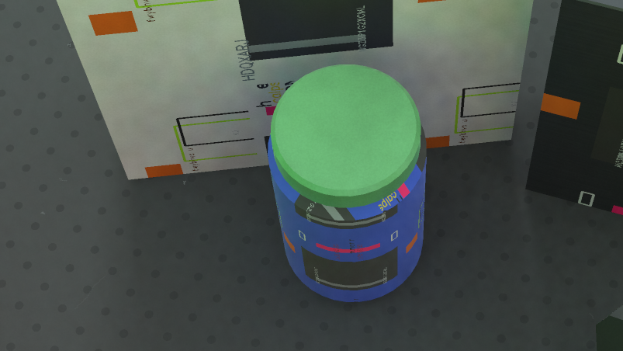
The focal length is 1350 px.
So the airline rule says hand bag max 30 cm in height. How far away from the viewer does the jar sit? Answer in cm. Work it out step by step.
Actual span ≈ 6.6 cm
Edge pixels: (272, 183), (424, 183)
Span in pixels = 424 − 272 = 152 px
Distance = focal length × actual span ÷ span in pixels = 1350 × 6.6 ÷ 152 = 58.6 cm
